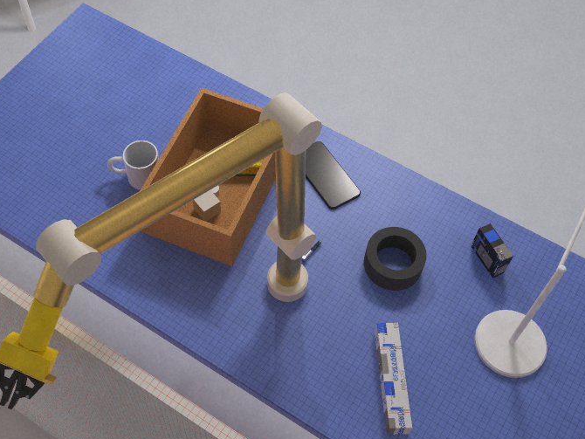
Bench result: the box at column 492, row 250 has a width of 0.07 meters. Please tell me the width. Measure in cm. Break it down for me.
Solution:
Actual size ~ 7.0 cm (from the question)
Answer: 7.0 cm
